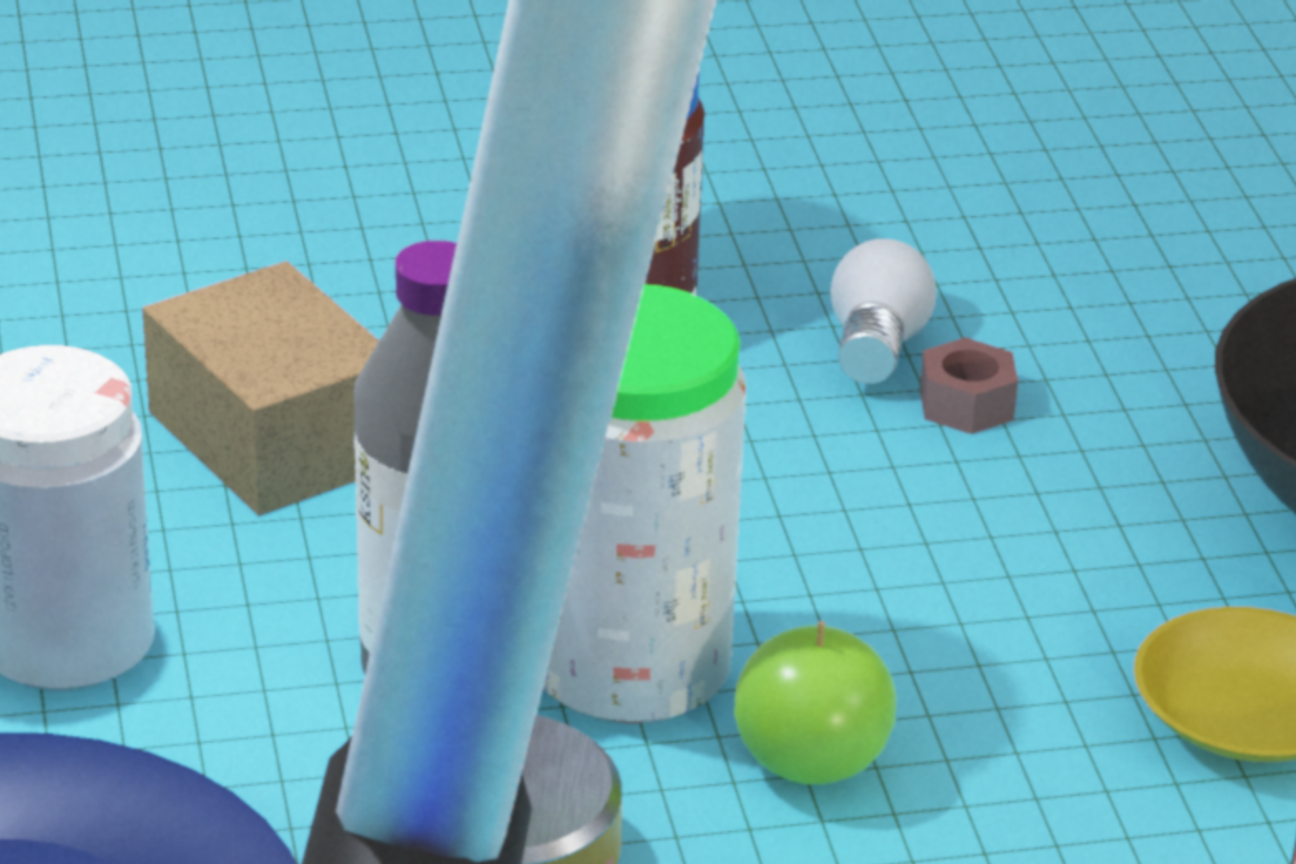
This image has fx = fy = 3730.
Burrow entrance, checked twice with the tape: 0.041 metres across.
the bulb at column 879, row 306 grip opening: 0.04 metres
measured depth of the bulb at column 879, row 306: 1.58 metres
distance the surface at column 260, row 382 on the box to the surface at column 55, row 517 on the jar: 0.15 metres
